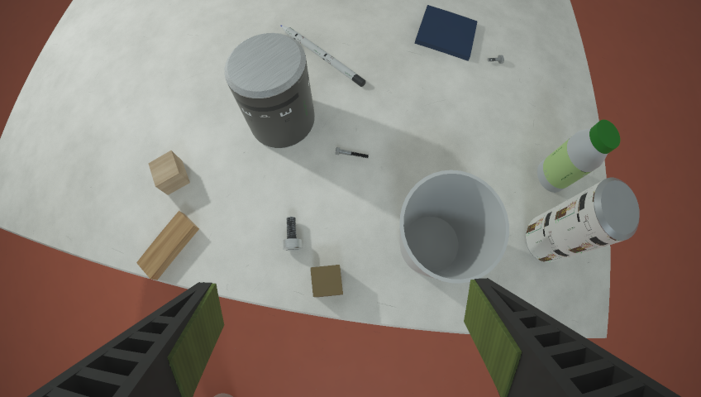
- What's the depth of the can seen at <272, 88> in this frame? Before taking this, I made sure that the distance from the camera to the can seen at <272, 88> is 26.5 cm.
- 26.5 cm.
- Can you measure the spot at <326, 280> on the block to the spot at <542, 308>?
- 21.6 cm.
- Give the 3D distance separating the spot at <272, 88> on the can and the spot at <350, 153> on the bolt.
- 11.4 cm.
